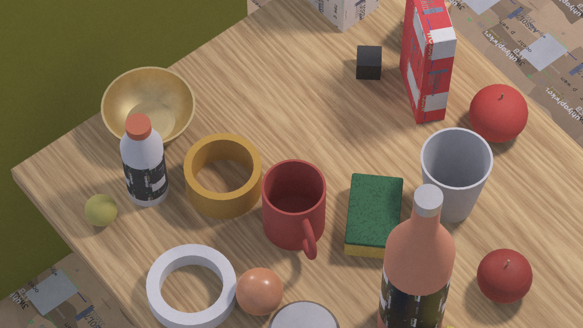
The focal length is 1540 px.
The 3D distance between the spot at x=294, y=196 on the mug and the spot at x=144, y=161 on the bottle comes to 0.7 ft.
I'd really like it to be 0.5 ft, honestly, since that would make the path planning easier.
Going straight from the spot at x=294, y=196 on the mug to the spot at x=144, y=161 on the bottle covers 0.7 ft.
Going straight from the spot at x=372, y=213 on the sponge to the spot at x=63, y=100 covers 2.5 ft.
